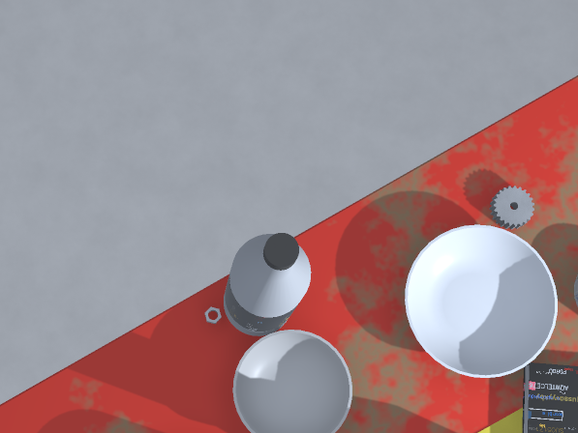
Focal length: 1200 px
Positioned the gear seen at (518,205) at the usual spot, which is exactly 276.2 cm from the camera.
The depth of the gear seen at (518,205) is 276.2 cm.
